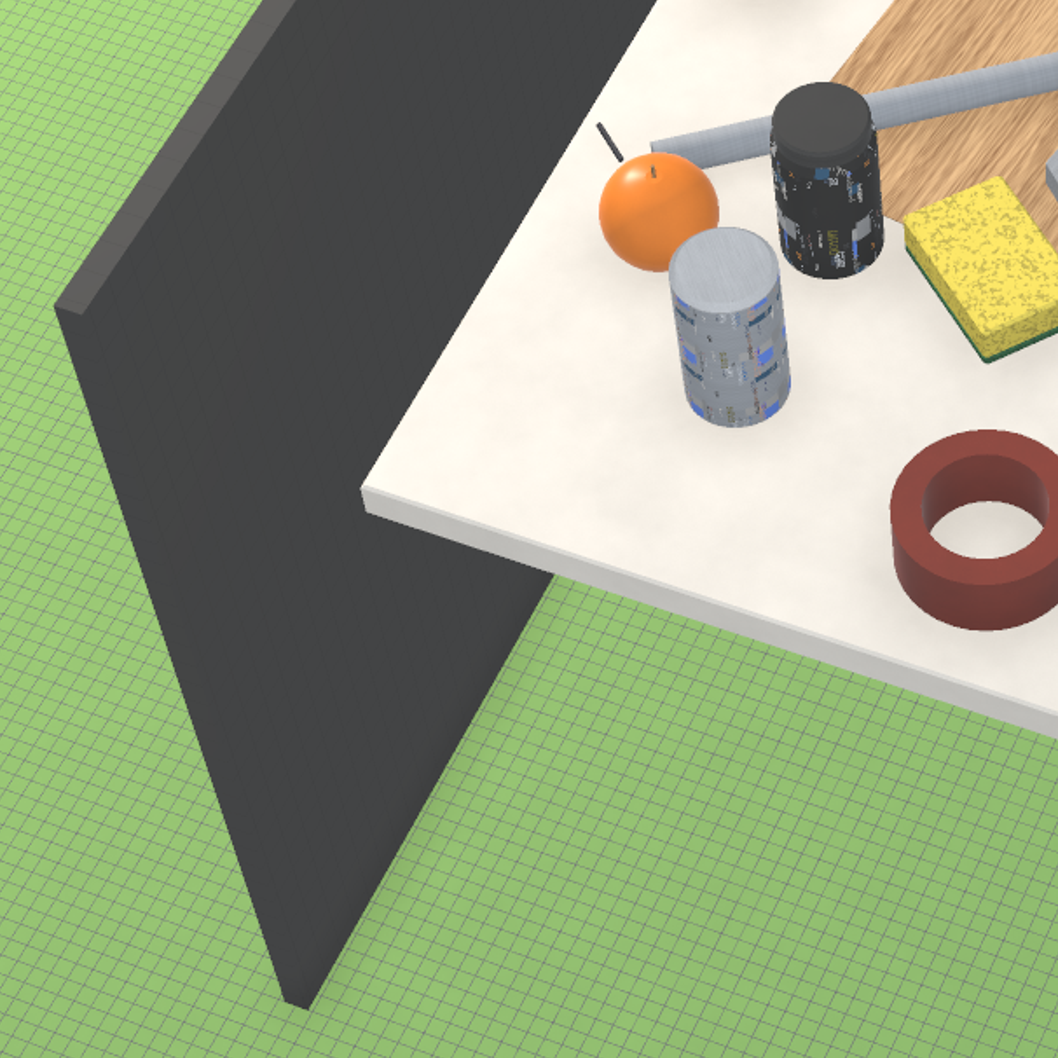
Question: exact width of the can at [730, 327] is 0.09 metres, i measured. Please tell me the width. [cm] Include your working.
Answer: Actual size = 9.0 cm, as given
So the width is 9.0 cm.
